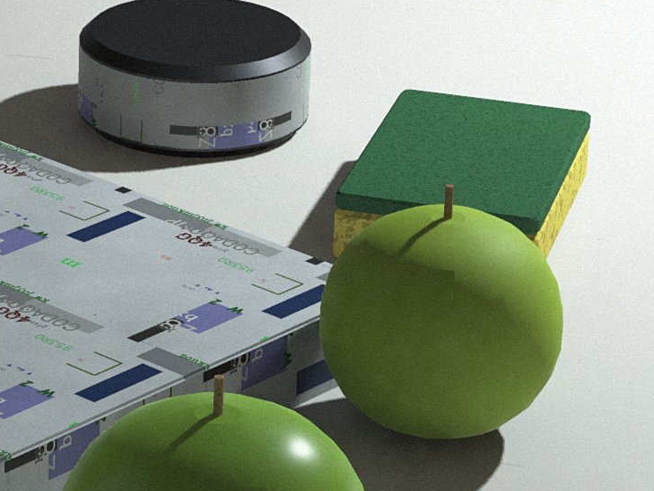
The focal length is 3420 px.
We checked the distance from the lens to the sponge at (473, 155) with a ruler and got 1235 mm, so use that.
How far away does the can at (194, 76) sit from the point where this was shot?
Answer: 1276 mm.
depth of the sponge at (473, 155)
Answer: 1235 mm.
